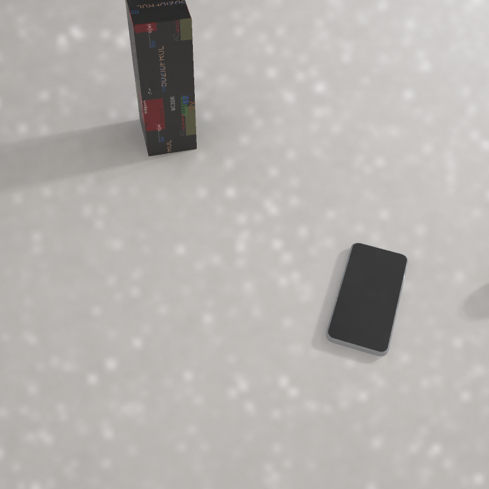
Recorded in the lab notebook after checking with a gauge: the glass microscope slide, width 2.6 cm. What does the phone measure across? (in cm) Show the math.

Distance: about 77.4 cm
Edges: (338, 291), (397, 307)
Size in the image = sqrt((397 - 338)^2 + (307 - 291)^2) = 61 px
Focal length: about 660 px
Real size = distance * size in the image / focal length = 77.4 * 61 / 660 = 7.2 cm
